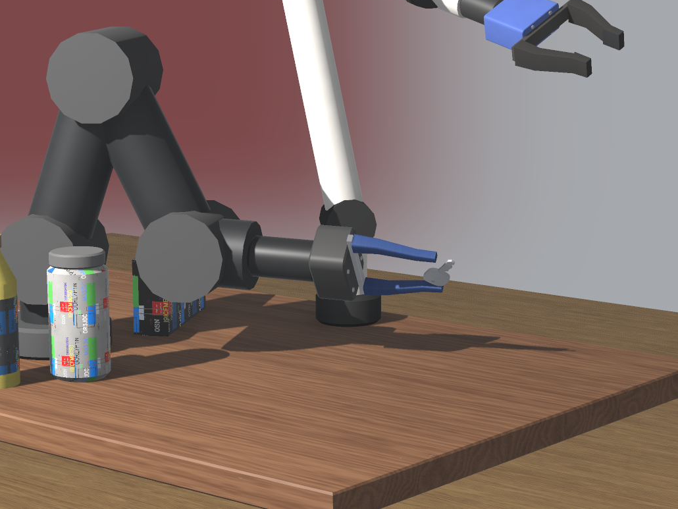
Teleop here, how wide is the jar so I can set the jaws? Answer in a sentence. I'd estimate 0.06 meters.
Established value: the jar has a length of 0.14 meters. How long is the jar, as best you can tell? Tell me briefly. 0.14 meters end to end.
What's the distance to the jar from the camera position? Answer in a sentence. The depth is 2.07 meters.
